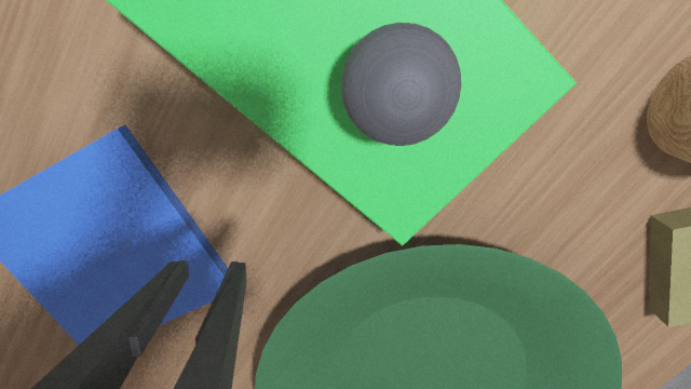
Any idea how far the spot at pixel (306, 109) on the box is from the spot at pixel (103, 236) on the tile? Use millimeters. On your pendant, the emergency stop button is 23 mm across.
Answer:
About 129 mm, straight-line.
